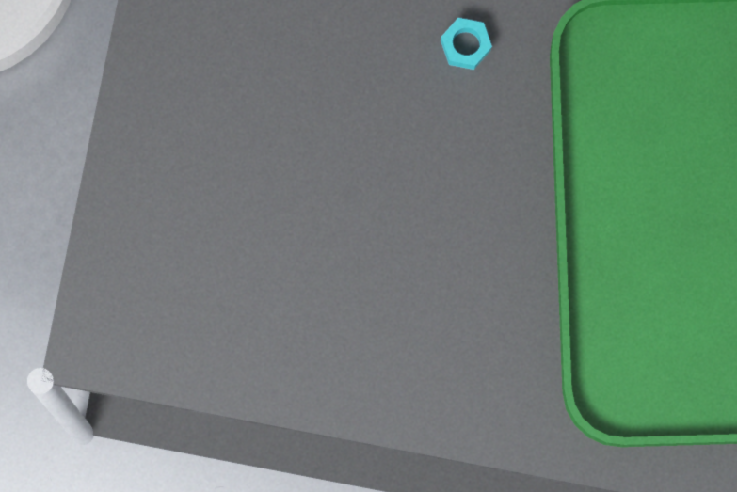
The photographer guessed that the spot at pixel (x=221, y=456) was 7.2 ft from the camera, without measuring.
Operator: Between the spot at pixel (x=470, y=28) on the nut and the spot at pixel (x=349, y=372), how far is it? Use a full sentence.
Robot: A straight line from the spot at pixel (x=470, y=28) on the nut to the spot at pixel (x=349, y=372) would be 0.5 ft long.
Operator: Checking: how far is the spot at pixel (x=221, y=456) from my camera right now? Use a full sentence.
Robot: The range from the camera to the spot at pixel (x=221, y=456) is 6 ft.
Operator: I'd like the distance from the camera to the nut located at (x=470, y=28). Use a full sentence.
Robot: The z-distance from the camera to the nut located at (x=470, y=28) is 5.1 ft.
